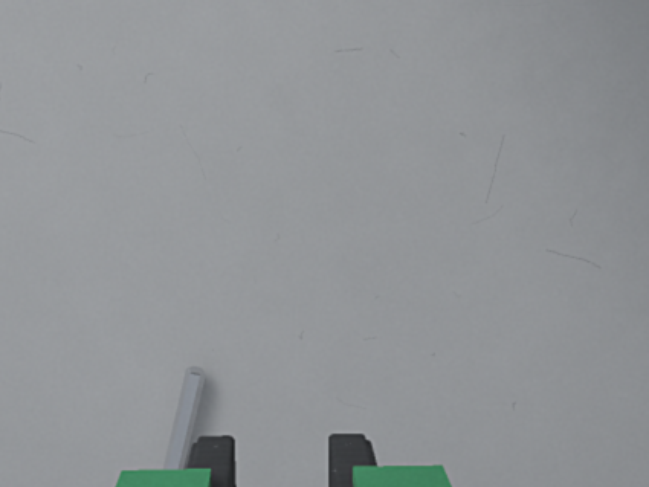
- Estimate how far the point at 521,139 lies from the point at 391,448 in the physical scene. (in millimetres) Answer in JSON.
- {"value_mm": 100}
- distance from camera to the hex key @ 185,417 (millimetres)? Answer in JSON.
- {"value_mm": 218}
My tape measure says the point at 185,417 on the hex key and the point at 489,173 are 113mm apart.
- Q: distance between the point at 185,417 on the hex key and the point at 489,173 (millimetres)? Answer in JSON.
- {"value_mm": 113}
